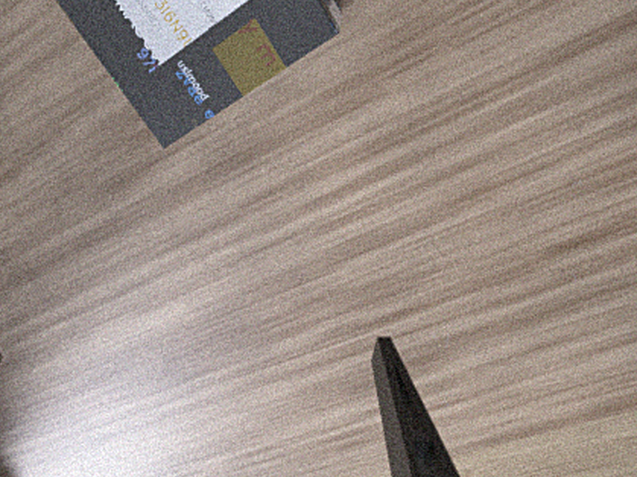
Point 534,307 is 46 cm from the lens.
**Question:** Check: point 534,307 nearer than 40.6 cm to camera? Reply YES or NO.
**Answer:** NO

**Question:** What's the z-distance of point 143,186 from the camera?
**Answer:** around 43.2 cm

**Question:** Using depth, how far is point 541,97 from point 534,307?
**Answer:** around 15.1 cm

